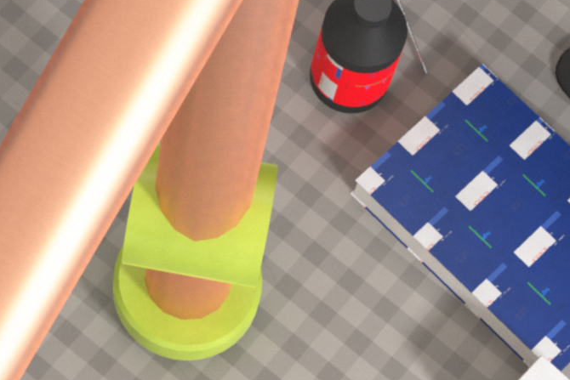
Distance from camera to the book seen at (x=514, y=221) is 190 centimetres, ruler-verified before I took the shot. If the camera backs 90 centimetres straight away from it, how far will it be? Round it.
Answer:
280 centimetres
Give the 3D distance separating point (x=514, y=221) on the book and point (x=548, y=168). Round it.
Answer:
7 centimetres
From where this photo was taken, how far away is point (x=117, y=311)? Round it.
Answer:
185 centimetres
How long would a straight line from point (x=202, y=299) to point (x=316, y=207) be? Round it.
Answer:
20 centimetres
